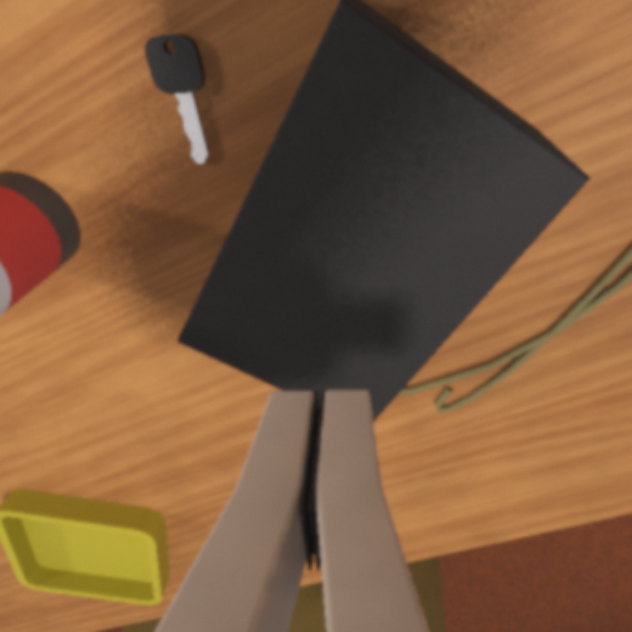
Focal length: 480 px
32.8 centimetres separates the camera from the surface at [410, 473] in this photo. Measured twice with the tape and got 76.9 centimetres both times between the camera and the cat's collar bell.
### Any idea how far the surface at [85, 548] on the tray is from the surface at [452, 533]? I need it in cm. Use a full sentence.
Going straight from the surface at [85, 548] on the tray to the surface at [452, 533] covers 30.3 centimetres.

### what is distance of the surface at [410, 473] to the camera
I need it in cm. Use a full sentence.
Measured from the camera, the surface at [410, 473] is 32.8 centimetres away.

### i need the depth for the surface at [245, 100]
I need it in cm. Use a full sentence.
The camera is separated from the surface at [245, 100] by 21 centimetres.

